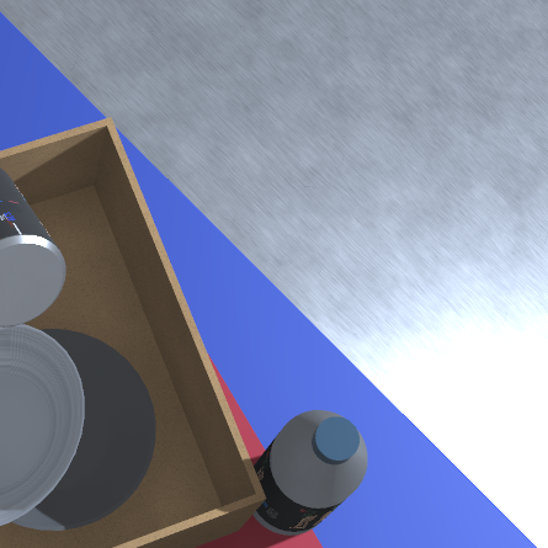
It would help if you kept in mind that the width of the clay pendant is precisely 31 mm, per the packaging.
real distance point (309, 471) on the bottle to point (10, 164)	312 mm
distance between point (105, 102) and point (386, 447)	972 mm
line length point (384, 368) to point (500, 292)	188 mm
